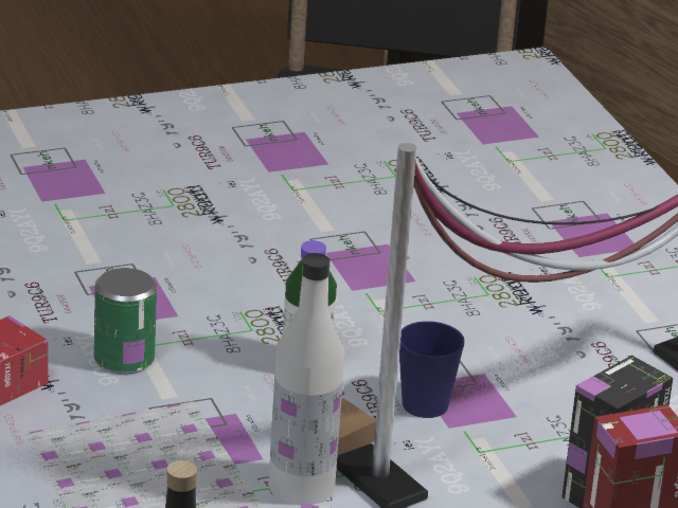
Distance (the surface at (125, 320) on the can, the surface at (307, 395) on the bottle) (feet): 1.1
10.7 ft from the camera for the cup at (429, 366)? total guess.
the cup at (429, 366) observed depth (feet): 10.3
